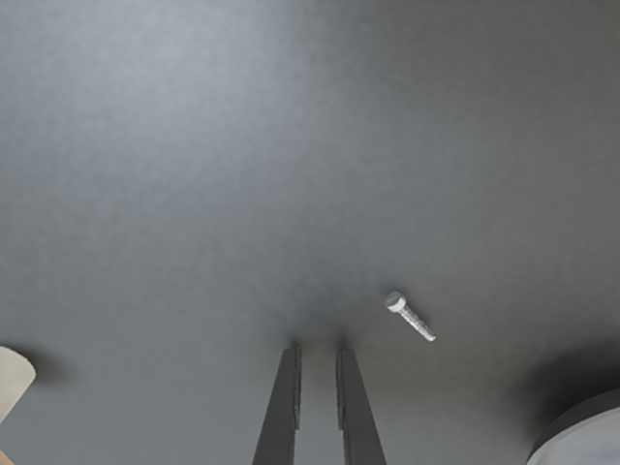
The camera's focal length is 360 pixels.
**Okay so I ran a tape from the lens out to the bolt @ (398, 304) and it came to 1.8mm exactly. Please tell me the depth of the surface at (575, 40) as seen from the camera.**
67mm.

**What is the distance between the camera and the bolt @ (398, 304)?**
About 97mm, going by the photo. Is 1.8mm a typo?

